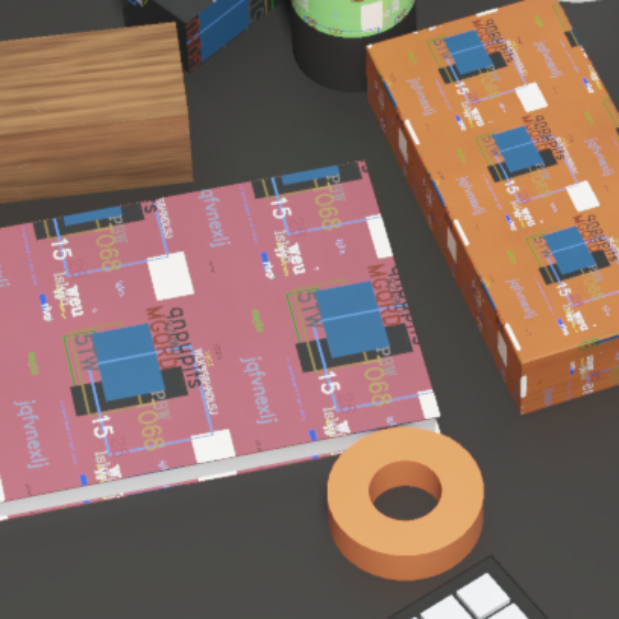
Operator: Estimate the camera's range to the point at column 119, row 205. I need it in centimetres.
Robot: 193 centimetres
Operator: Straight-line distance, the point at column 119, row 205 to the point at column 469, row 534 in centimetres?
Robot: 25 centimetres
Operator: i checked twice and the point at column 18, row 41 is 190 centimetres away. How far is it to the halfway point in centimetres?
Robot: 95 centimetres
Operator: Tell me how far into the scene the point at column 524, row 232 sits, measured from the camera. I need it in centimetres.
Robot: 184 centimetres
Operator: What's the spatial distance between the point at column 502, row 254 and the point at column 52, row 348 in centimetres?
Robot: 20 centimetres
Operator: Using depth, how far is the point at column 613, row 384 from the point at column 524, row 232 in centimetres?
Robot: 8 centimetres
